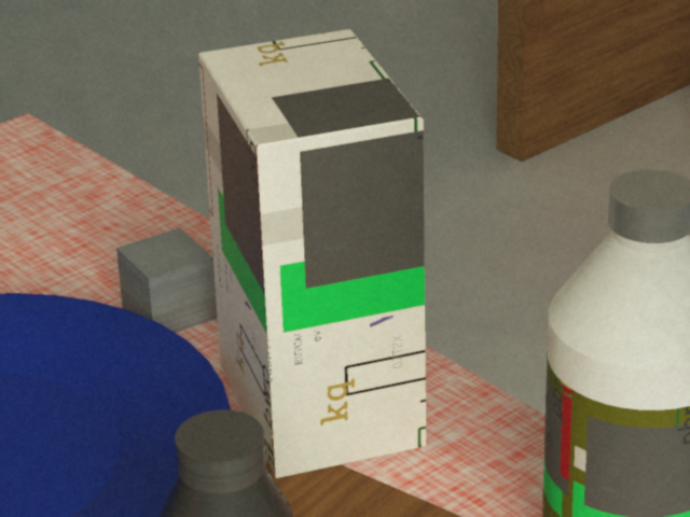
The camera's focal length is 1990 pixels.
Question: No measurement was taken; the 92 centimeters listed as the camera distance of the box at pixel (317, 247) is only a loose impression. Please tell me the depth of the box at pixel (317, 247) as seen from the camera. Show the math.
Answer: Physical span ≈ 18.2 cm
Endpoints: (307, 35), (337, 464)
Span in pixels = √((337 − 307)² + (464 − 35)²) = 430 px
Depth = focal length × physical span ÷ span in pixels = 1990 × 18.2 ÷ 430 = 84.2 cm
